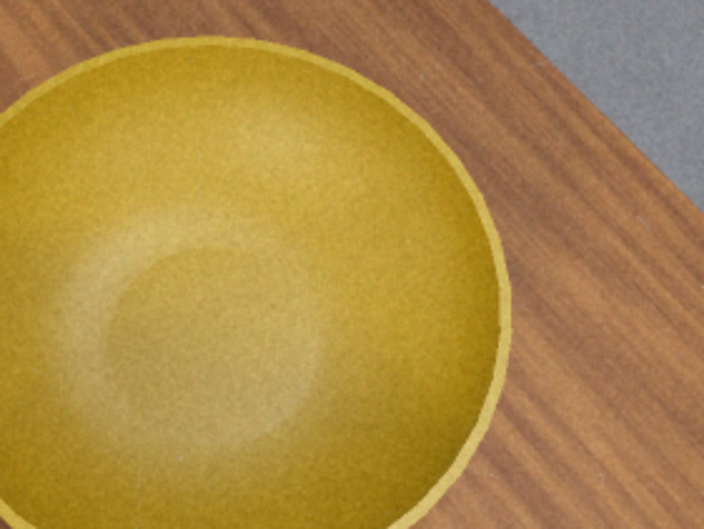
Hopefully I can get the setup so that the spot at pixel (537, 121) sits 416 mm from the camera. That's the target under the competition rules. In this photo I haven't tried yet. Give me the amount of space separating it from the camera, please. 372 mm
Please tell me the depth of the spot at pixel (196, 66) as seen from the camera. 319 mm
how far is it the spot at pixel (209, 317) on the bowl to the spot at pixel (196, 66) 74 mm
